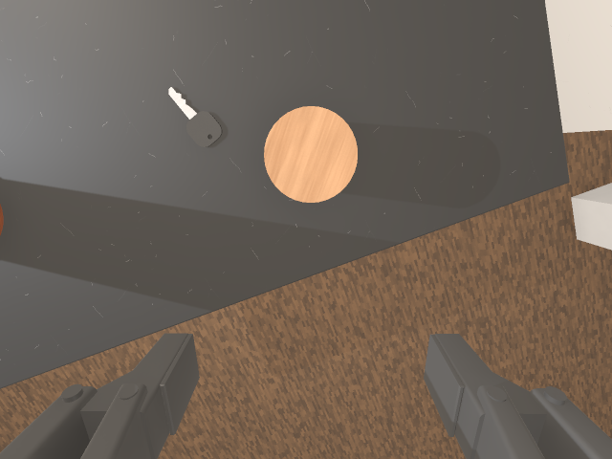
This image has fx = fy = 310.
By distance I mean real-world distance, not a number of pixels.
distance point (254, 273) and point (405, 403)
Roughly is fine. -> about 134 cm
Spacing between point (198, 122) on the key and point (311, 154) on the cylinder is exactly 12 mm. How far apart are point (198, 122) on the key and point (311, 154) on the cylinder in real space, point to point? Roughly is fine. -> 12 mm can't be right. It looks like about 12 cm.
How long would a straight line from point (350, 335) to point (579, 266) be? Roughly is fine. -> about 94 cm
